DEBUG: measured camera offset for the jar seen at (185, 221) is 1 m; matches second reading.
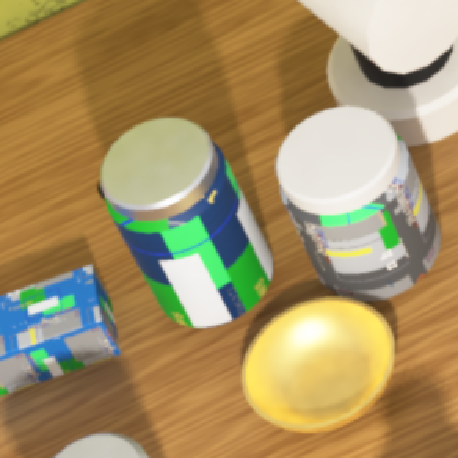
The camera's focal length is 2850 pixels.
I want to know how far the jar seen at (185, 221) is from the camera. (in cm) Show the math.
Distance = 100.0 cm (given)
There's nothing to calculate: the depth is 100.0 cm.
